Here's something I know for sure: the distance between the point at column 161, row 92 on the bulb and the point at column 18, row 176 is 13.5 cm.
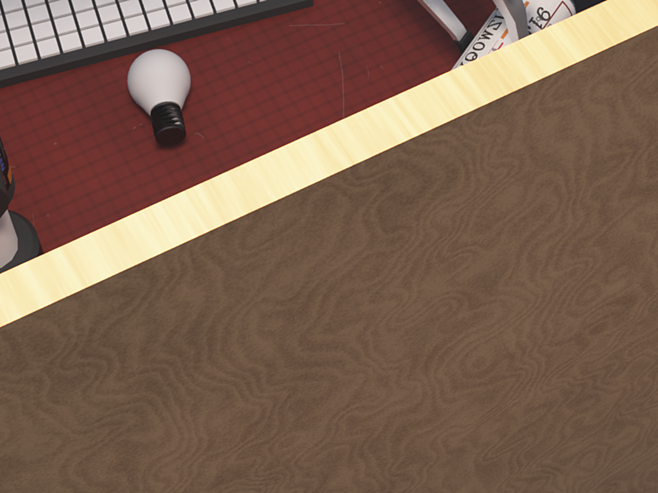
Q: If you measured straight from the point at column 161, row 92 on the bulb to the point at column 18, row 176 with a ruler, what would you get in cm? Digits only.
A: 13.5
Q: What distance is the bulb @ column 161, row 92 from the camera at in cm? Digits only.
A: 128.5
